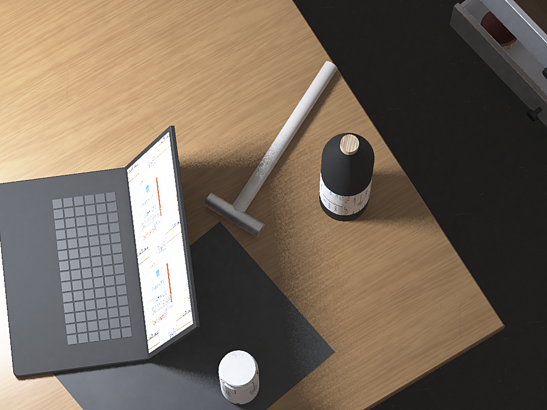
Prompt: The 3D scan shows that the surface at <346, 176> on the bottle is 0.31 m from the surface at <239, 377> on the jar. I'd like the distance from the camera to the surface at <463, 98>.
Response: About 3.6 m

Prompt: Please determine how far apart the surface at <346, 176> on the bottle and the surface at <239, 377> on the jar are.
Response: 0.31 m

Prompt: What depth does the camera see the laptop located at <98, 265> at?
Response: About 2.92 m

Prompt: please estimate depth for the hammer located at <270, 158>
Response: About 2.95 m

